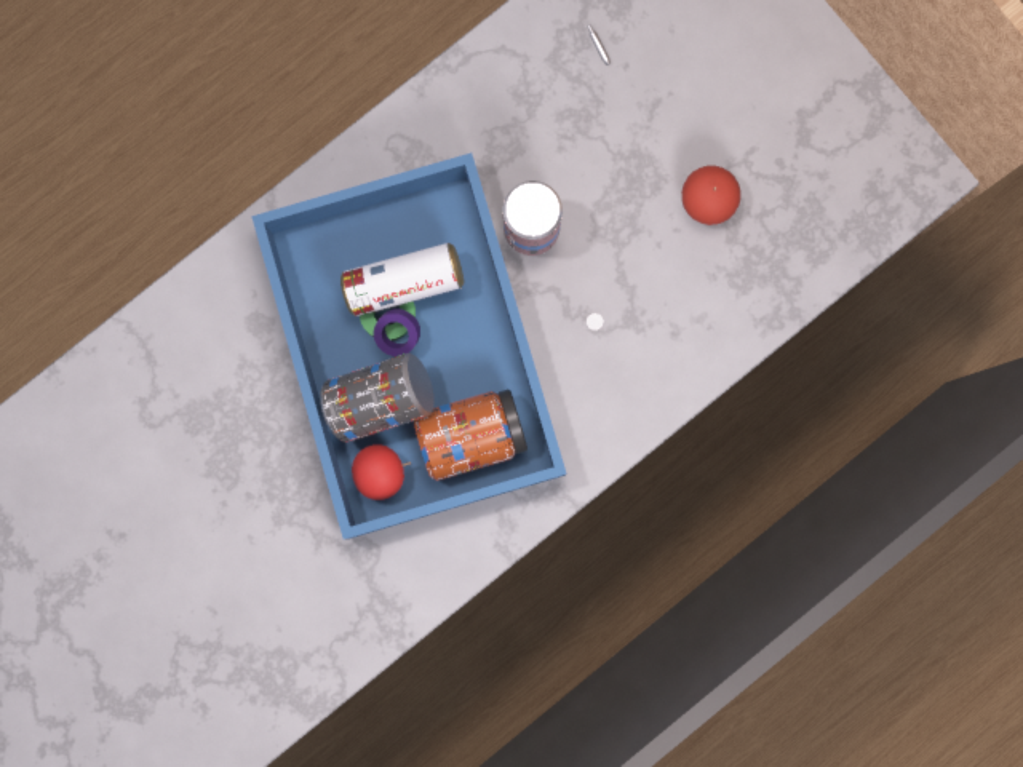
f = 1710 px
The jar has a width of 0.08 m.
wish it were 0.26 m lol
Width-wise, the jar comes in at 0.08 m.
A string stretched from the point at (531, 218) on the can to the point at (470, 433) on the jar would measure 0.25 m.
